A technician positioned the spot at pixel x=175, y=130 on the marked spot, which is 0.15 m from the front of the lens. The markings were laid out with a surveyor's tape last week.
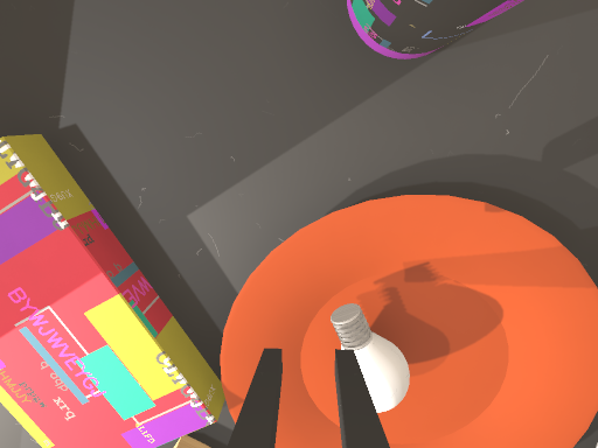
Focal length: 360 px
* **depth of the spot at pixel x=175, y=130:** 0.15 m
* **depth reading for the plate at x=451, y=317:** 0.163 m
